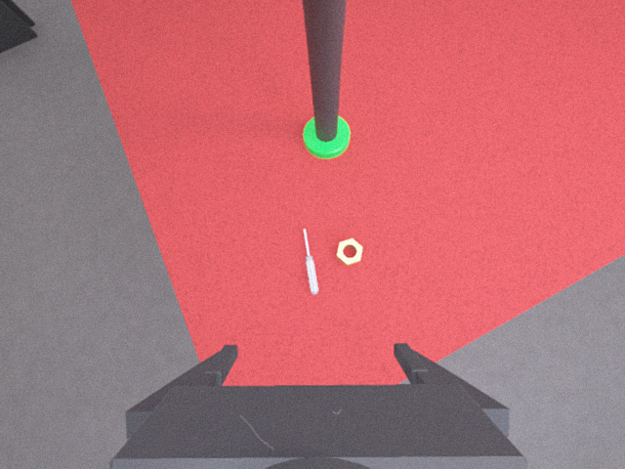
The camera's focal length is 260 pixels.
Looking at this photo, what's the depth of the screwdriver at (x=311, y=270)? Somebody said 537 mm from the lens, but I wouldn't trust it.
447 mm
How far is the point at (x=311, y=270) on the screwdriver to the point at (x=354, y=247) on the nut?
84 mm
